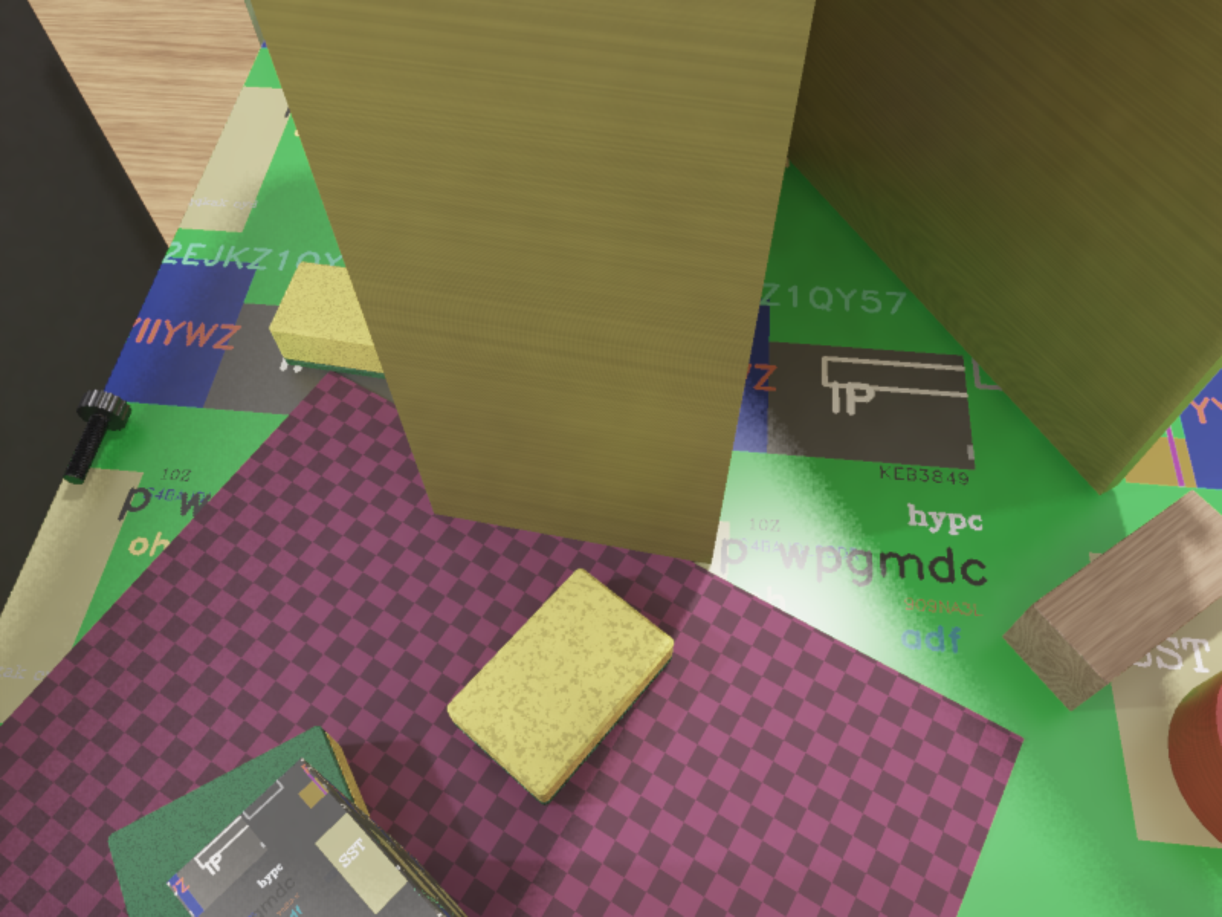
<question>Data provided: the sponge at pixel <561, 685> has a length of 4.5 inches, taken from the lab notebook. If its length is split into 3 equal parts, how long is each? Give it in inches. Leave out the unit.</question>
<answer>1.5</answer>
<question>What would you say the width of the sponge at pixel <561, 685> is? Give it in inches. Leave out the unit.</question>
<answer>3</answer>
